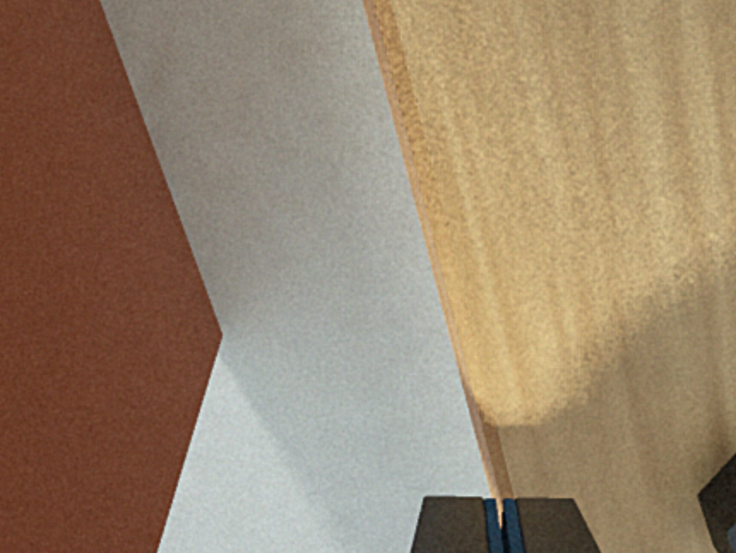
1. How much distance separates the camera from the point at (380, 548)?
Approx. 117.7 cm.
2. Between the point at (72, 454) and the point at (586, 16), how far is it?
Approx. 51.7 cm.
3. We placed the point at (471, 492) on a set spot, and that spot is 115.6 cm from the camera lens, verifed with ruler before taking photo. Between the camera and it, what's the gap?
115.6 cm.
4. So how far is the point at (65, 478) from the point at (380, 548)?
Approx. 74 cm.
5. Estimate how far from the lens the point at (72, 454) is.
Approx. 54.1 cm.
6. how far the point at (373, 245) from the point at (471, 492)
Approx. 40.5 cm.
